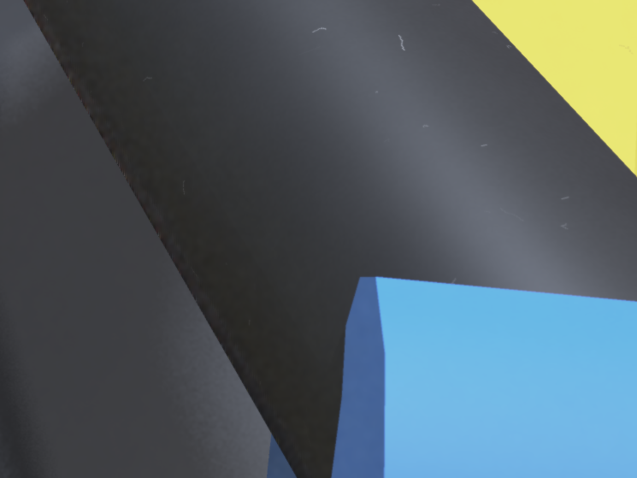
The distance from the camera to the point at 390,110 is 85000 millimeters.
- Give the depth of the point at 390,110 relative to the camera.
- I think there's been a mix-up: it looks like 282 millimeters, not 85000 millimeters.
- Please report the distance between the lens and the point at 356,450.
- Roughly 235 millimeters.
